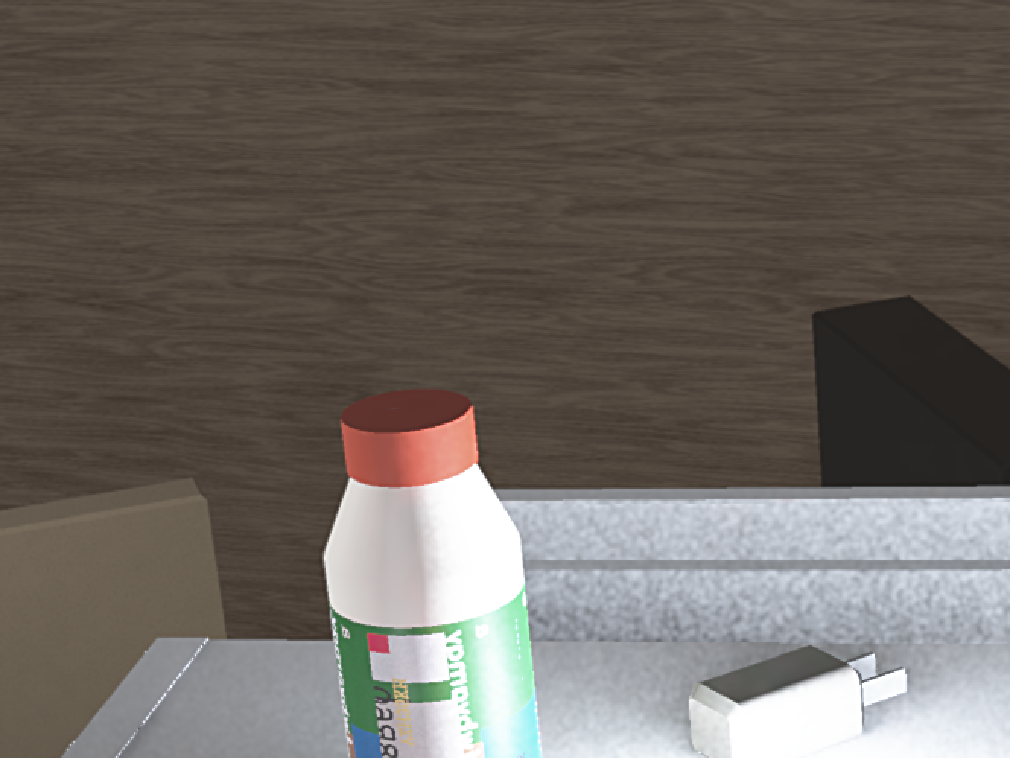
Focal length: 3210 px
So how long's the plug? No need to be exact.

~0.06 m

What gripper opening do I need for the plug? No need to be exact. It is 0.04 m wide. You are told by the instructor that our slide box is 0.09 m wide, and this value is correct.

0.04 m

